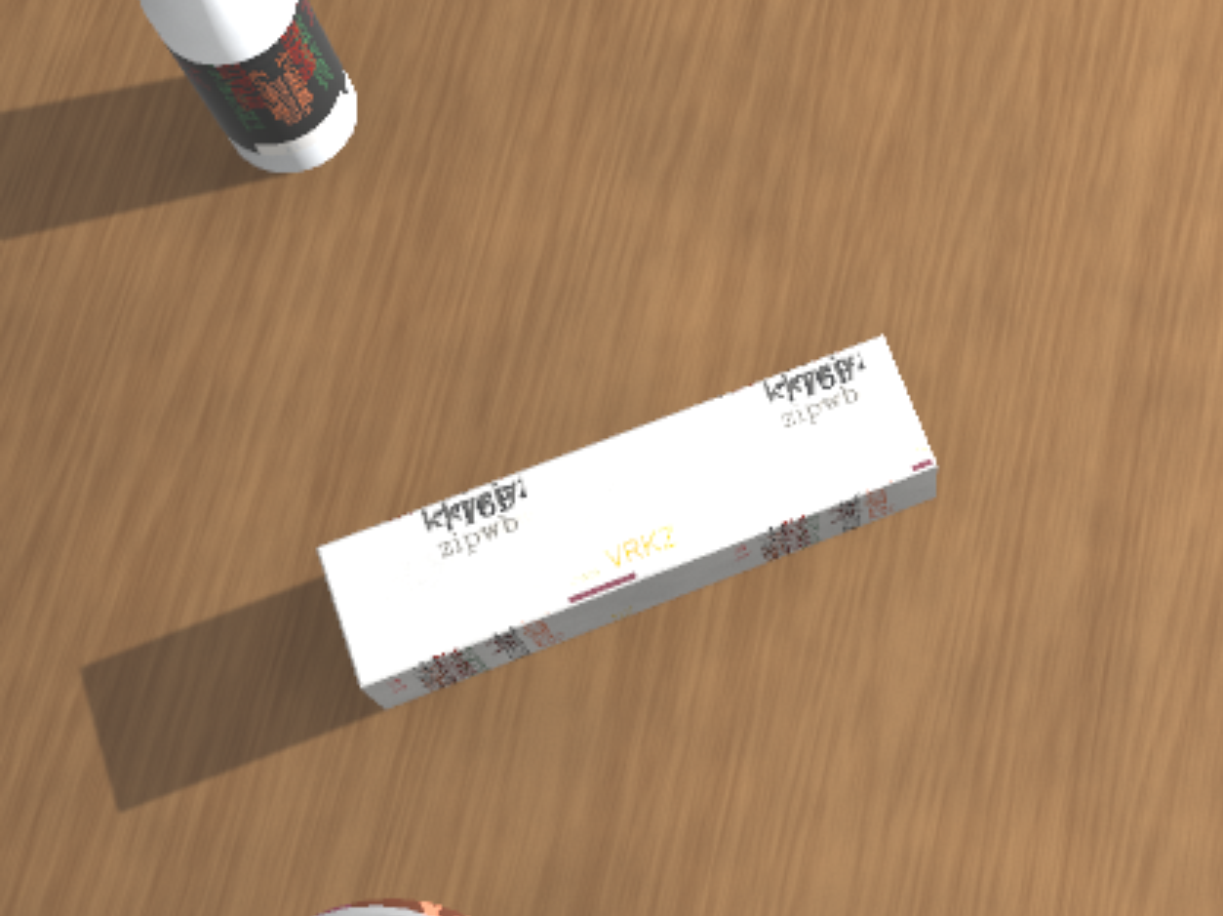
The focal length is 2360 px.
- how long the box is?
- approximately 17.9 cm
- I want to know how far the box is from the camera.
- approximately 70.1 cm
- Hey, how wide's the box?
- approximately 5.1 cm
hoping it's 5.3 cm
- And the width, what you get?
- approximately 5.1 cm
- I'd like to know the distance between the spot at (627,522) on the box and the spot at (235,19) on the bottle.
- approximately 18.6 cm
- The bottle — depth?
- approximately 68.7 cm
